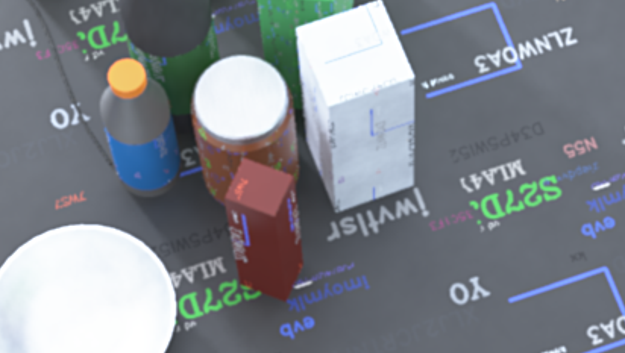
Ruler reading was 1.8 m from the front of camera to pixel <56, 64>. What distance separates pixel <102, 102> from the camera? Approx. 1.65 m.
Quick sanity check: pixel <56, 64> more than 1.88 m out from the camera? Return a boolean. False
